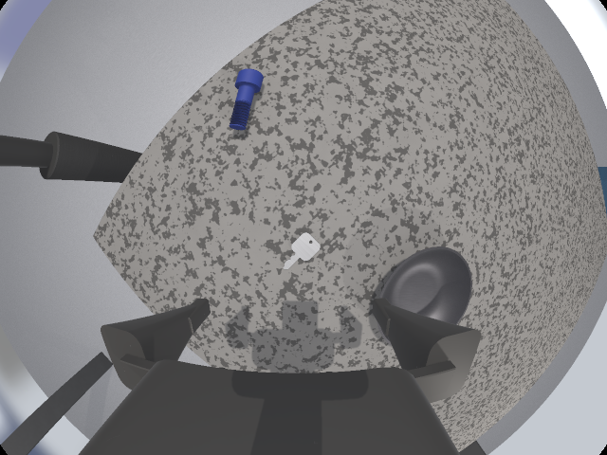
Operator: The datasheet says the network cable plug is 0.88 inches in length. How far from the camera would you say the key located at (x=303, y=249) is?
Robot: approximately 10.5 inches
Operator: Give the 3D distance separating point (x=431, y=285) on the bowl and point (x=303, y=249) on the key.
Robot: approximately 7.2 inches
